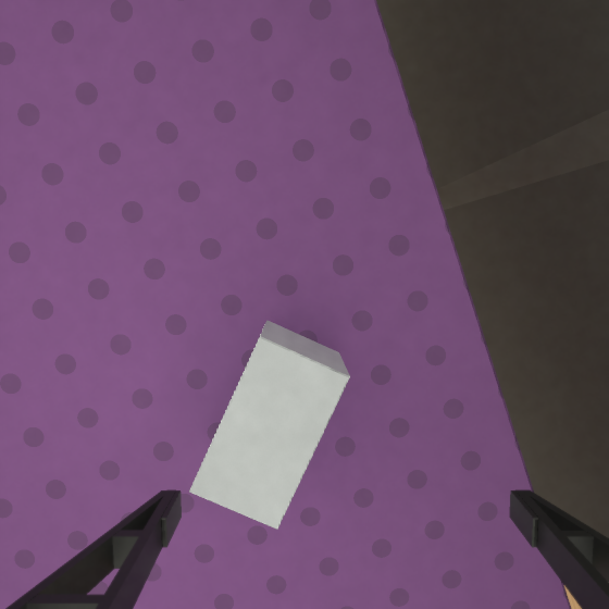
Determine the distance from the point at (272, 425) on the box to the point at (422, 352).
About 118mm, straight-line.
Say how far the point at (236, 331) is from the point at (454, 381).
It comes to 146mm.
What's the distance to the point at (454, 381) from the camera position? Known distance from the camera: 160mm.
That's 160mm.
